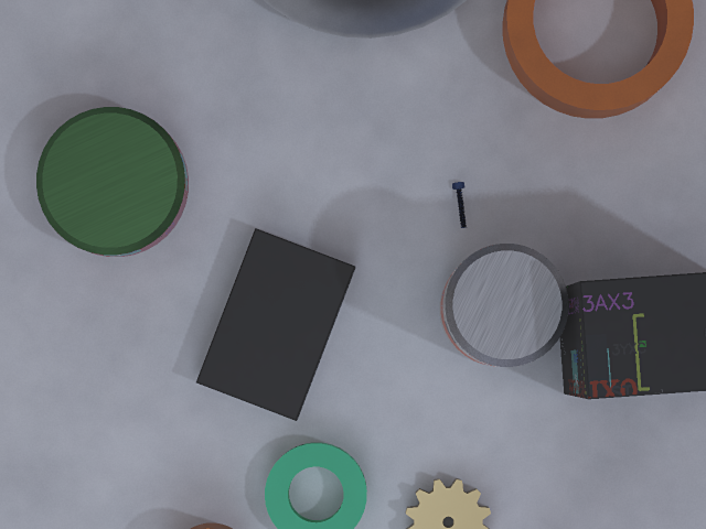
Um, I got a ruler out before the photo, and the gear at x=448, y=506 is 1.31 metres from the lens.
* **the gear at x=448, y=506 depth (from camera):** 1.31 metres
